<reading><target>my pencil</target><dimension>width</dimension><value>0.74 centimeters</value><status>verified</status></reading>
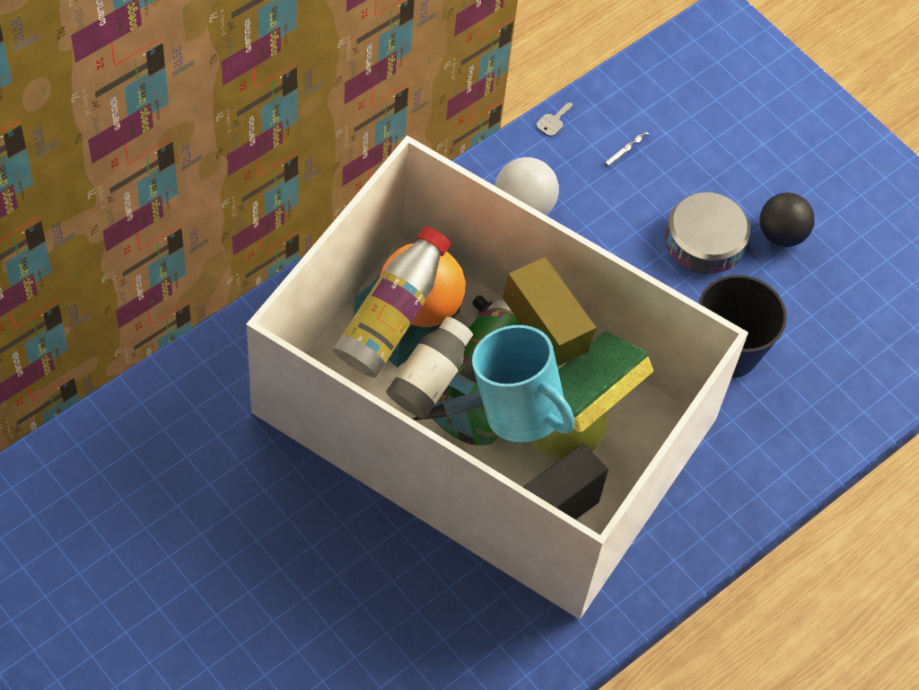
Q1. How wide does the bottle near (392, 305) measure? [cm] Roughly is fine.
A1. The true width of the bottle near (392, 305) is 5 centimeters.

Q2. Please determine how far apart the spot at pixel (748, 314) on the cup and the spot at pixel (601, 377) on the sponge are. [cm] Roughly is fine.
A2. In the real scene, the spot at pixel (748, 314) on the cup and the spot at pixel (601, 377) on the sponge are separated by 24 centimeters, point to point.

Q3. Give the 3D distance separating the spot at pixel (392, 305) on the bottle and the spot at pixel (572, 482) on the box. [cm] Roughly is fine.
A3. A string stretched from the spot at pixel (392, 305) on the bottle to the spot at pixel (572, 482) on the box would measure 24 centimeters.

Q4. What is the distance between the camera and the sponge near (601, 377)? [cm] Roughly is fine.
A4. Seen from the camera, the sponge near (601, 377) lies at a depth of 185 centimeters.

